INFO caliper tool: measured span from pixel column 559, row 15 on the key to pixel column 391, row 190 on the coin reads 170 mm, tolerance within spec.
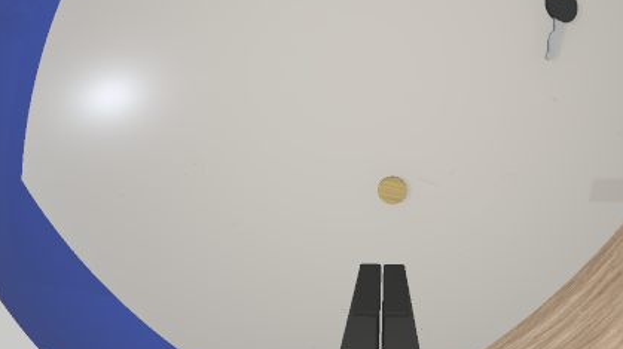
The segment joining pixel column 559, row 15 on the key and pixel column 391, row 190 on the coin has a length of 170 mm.
